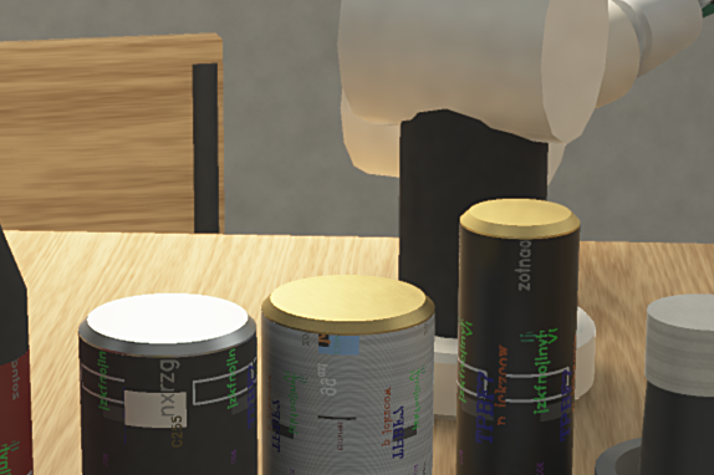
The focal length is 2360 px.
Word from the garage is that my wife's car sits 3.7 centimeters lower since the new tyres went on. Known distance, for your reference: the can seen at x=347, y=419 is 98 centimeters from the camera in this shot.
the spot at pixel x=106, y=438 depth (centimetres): 96
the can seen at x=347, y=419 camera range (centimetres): 98
